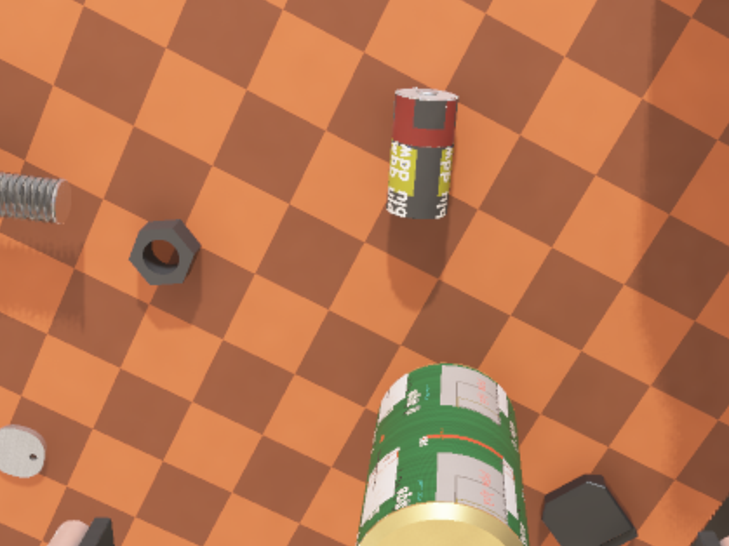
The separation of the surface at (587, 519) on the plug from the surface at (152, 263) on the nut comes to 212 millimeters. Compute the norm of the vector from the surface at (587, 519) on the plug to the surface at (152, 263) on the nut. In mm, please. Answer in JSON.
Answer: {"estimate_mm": 212}
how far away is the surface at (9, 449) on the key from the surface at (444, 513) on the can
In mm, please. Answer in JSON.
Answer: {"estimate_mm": 223}
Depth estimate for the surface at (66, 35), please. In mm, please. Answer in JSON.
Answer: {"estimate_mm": 372}
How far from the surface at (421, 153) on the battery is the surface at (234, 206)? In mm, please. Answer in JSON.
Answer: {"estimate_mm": 84}
